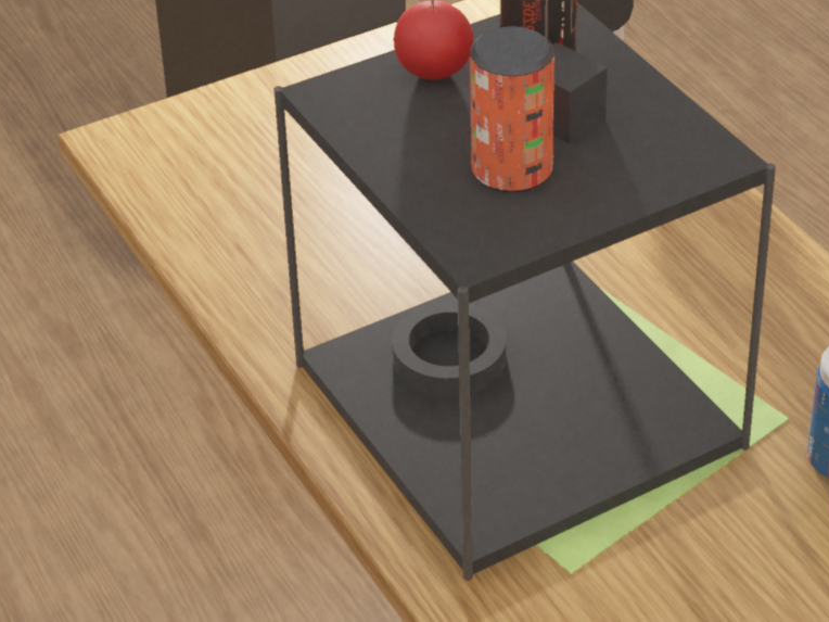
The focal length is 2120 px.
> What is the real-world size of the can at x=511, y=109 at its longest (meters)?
Approximately 0.13 m.
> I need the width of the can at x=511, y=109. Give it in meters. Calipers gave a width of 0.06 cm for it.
0.06 cm can't be right. It looks like about 0.06 m.
